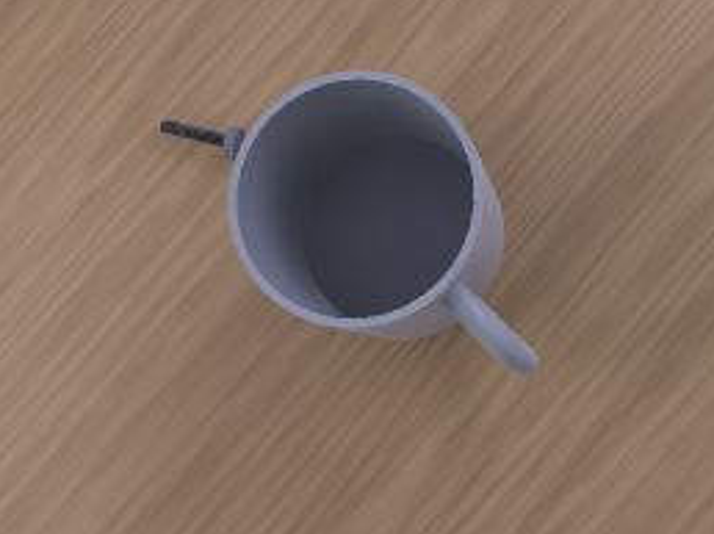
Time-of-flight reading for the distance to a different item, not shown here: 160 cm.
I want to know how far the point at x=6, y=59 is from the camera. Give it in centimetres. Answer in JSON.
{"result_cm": 51.8}

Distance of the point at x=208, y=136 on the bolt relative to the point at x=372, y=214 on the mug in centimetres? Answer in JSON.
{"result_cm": 7.8}

